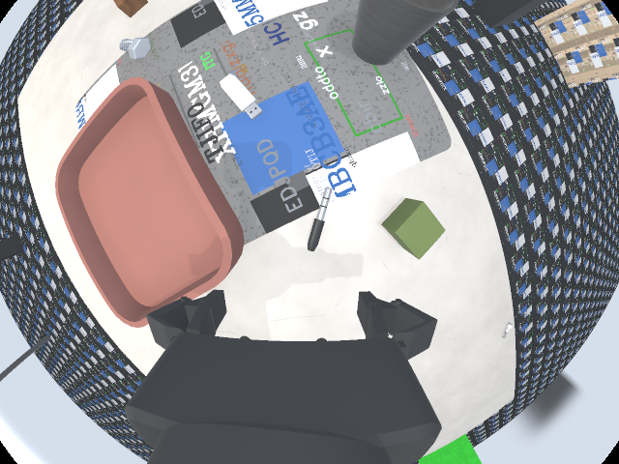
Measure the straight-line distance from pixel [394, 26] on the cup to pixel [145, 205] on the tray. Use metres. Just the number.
0.272
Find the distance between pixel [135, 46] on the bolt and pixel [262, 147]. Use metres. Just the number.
0.197
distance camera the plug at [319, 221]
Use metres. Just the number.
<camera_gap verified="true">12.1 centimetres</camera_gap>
0.121
